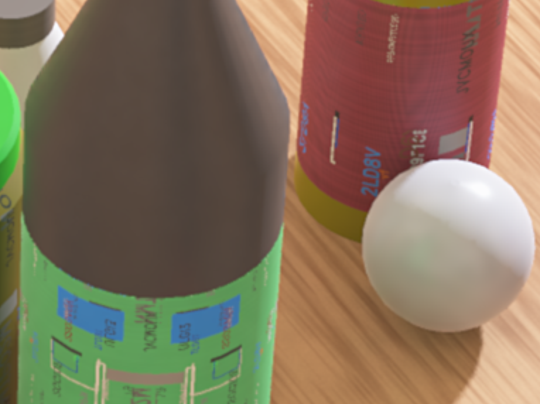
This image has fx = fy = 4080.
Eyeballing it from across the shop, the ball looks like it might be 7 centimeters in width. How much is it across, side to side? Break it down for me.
Distance ≈ 134.0 cm
Opposite edges: (362, 245), (533, 245)
Size in pixels = 533 − 362 = 171 px
Real size = distance × size in pixels ÷ focal length = 134.0 × 171 ÷ 4080 = 5.6 cm
